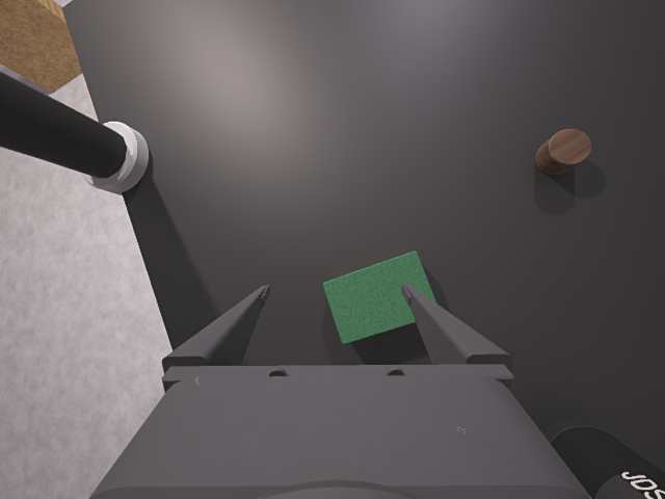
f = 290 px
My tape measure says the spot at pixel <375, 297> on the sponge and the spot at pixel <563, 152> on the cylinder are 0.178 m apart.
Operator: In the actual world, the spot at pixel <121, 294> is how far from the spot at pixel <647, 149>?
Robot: 1.451 m
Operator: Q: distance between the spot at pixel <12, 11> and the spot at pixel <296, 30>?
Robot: 1.476 m
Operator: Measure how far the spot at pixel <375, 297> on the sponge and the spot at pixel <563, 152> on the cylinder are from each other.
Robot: 0.178 m
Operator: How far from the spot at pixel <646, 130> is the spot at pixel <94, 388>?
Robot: 1.62 m
